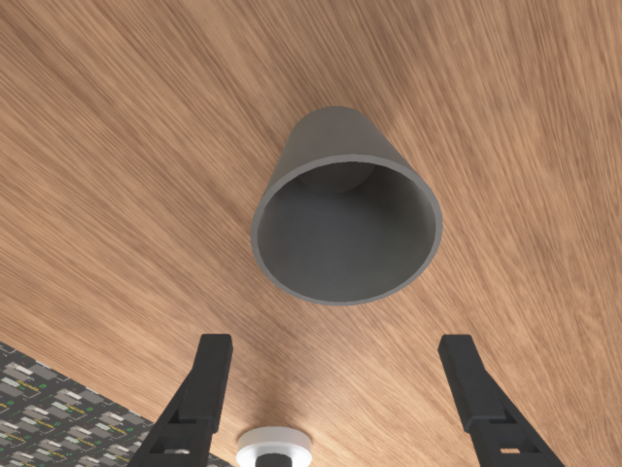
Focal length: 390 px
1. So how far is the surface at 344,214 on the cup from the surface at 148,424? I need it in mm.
2422mm
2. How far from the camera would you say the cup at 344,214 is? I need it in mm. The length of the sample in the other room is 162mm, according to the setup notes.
239mm
